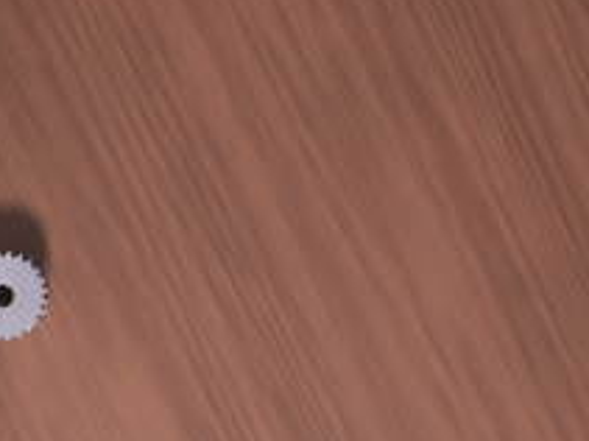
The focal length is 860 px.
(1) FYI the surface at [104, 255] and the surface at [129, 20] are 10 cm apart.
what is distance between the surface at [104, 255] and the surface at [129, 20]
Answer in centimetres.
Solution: 10
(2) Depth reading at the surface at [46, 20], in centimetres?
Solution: 34.6
